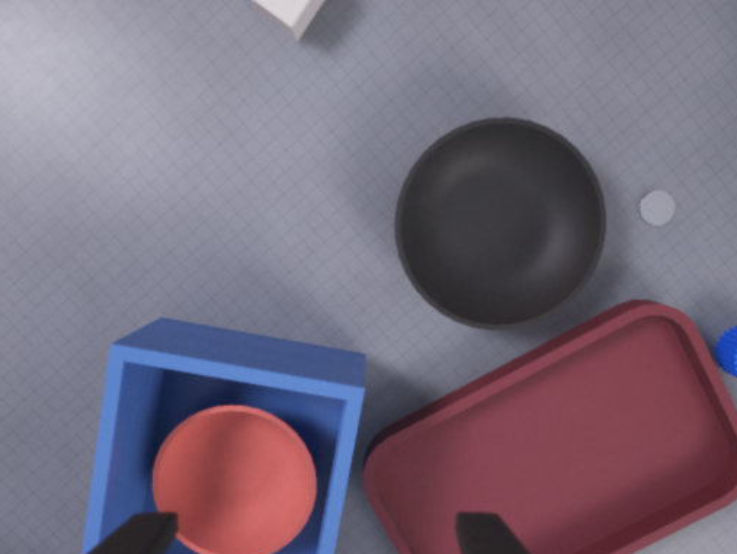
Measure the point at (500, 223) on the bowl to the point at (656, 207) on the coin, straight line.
About 8.7 cm, straight-line.
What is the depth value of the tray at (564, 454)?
It's 34.5 cm away.
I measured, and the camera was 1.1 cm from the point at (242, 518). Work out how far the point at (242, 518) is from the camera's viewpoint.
I think there's been a mix-up: it looks like 34.1 cm, not 1.1 cm.
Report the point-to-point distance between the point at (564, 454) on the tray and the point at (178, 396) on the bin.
They're about 22.4 cm apart.
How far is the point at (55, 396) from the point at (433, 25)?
approx 29.5 cm
